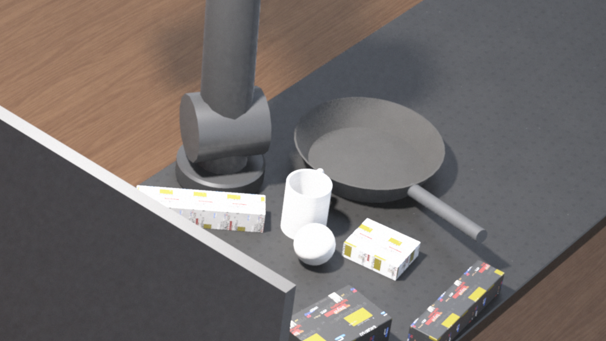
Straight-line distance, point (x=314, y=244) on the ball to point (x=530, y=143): 1.7 ft.
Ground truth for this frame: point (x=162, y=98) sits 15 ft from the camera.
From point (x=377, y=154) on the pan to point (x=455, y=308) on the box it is 1.3 ft.
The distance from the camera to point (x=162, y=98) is 15 ft.
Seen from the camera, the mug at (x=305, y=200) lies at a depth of 9.7 ft.
